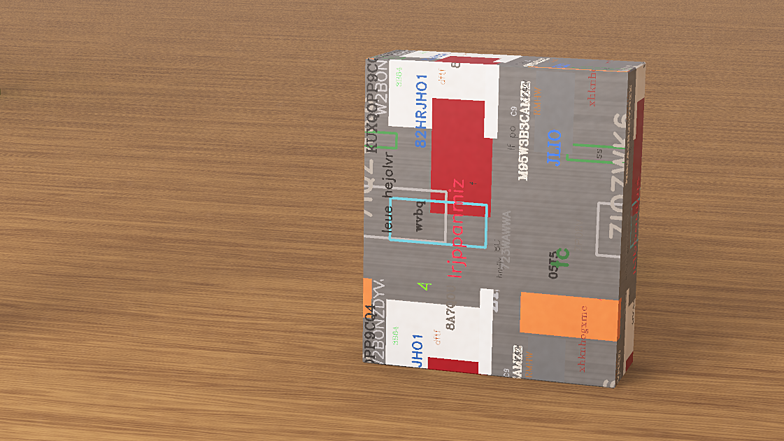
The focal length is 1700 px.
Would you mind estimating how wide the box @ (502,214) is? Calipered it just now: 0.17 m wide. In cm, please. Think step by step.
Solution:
True size = 17.0 cm (given)
No estimate is needed, so the answer is 17.0 cm.
